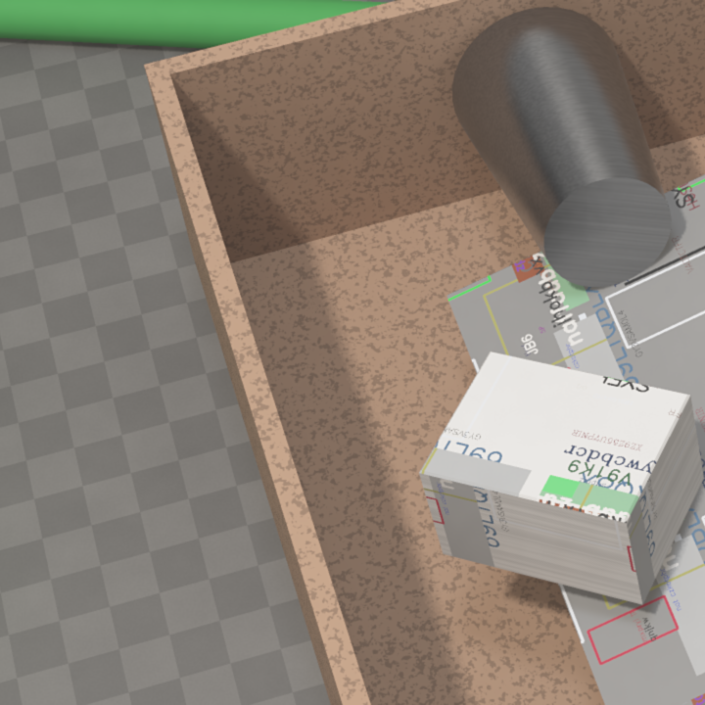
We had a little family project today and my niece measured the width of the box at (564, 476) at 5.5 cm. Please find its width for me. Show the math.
Physical span = 5.5 cm (your figure)
No estimate is needed, so the answer is 5.5 cm.
